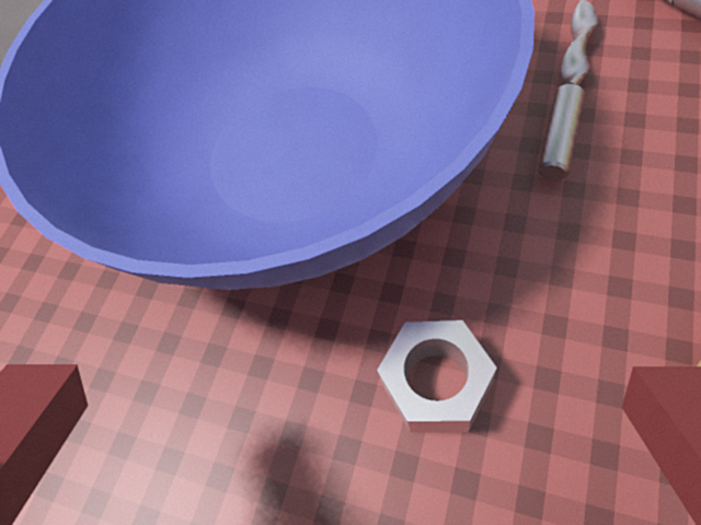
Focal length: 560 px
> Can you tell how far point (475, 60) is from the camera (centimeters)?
16.6 centimeters
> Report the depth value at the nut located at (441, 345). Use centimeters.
14.7 centimeters
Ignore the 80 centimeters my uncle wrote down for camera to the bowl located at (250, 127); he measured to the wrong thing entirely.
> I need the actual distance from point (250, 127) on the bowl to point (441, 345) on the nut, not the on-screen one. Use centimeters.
10.8 centimeters
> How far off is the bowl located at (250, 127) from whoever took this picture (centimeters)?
20.2 centimeters
